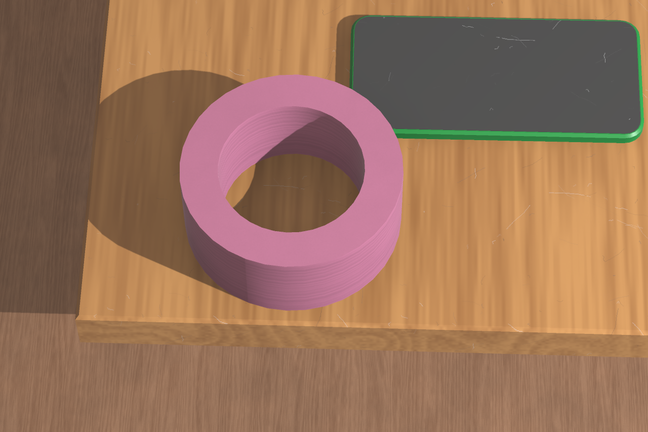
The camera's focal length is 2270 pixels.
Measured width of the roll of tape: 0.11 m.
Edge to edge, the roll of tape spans 0.11 m.
